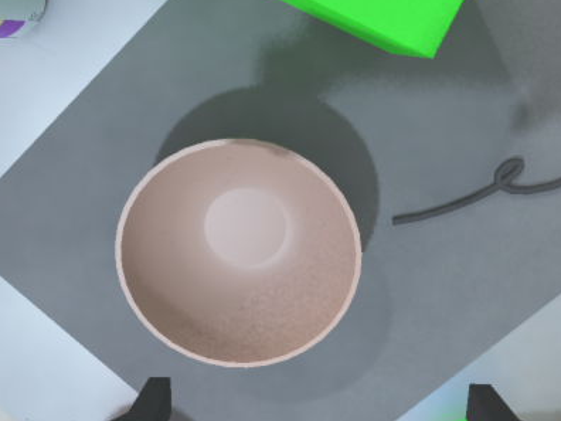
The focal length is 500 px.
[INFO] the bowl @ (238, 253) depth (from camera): 0.322 m
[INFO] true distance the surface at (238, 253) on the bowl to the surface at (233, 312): 0.036 m
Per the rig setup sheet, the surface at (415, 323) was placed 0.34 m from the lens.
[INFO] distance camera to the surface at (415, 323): 0.34 m
